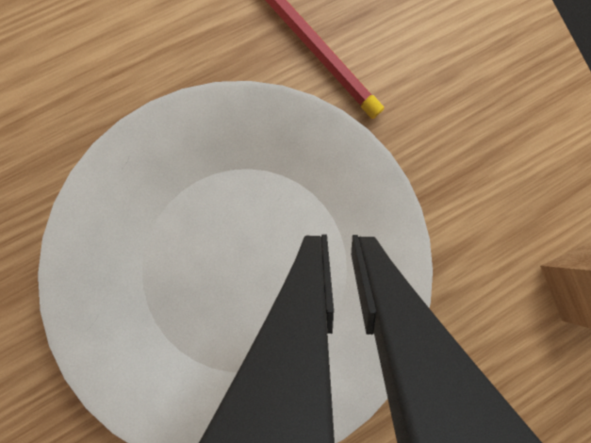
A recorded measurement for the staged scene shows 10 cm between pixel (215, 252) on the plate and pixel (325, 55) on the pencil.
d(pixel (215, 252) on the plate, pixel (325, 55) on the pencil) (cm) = 10
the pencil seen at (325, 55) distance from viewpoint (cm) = 17.2
